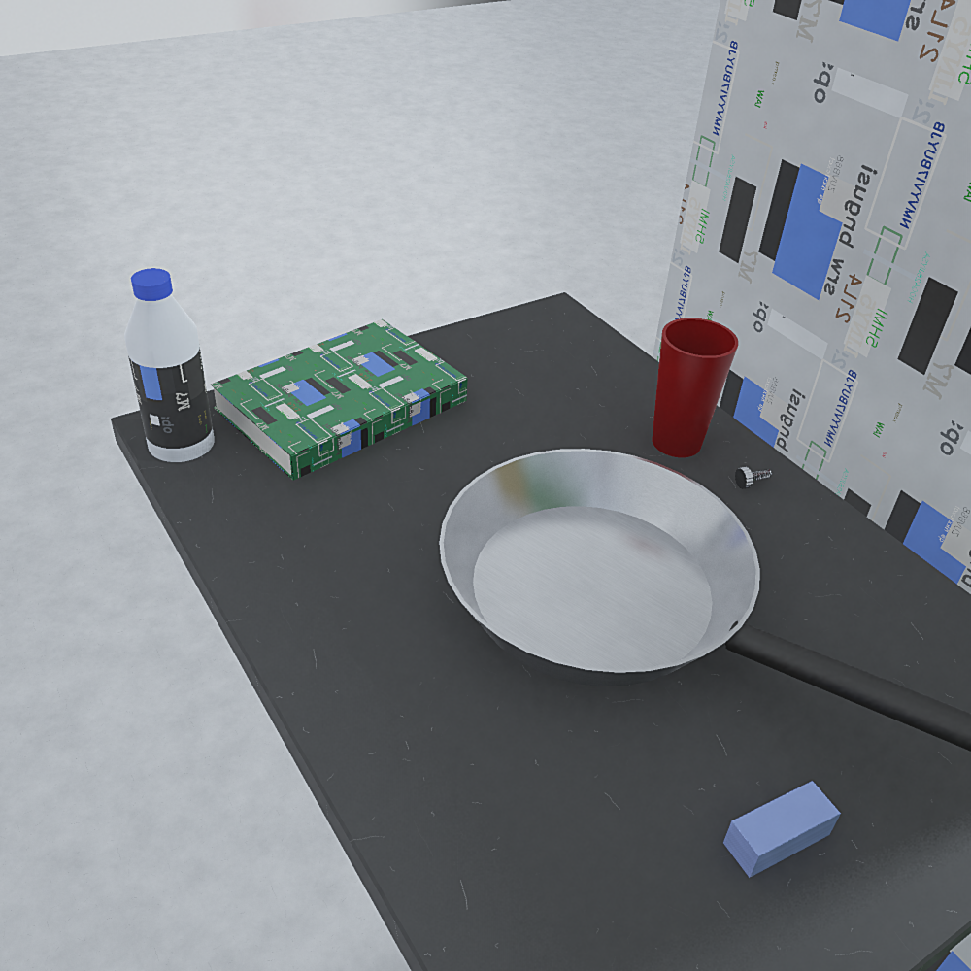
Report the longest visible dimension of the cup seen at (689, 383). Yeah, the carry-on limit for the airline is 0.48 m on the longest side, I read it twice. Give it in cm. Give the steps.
Depth: about 87.9 cm
Edges: (662, 452), (706, 320)
Apparent size = sqrt((706 - 662)^2 + (452 - 320)^2) = 139 px
Focal length: about 970 px
Actual size = depth * apparent size / focal length = 87.9 * 139 / 970 = 12.6 cm
